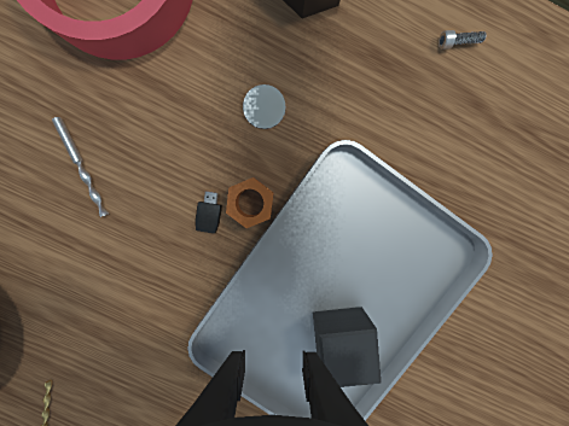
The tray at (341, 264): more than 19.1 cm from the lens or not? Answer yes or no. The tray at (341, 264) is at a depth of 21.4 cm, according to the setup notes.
Yes.
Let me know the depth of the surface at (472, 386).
About 22.9 cm.
